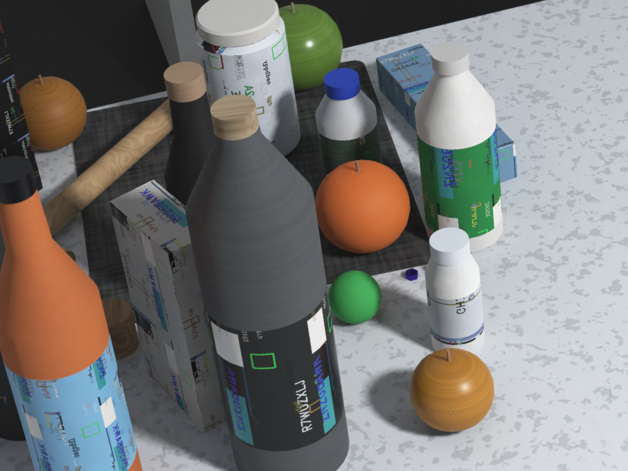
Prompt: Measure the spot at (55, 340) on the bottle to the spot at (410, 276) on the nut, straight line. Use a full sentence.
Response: A straight line from the spot at (55, 340) on the bottle to the spot at (410, 276) on the nut would be 0.39 m long.

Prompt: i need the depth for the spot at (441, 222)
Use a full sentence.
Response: The range from the camera to the spot at (441, 222) is 1.56 m.

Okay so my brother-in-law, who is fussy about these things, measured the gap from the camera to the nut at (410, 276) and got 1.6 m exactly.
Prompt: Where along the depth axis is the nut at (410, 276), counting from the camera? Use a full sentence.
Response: The camera sees the nut at (410, 276) at a depth of 1.6 m.

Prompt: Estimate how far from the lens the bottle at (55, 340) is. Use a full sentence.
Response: Measured from the camera, the bottle at (55, 340) is 1.3 m away.

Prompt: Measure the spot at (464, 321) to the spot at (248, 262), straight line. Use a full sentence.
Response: Taking depth into account, the spot at (464, 321) and the spot at (248, 262) are 0.27 m apart.

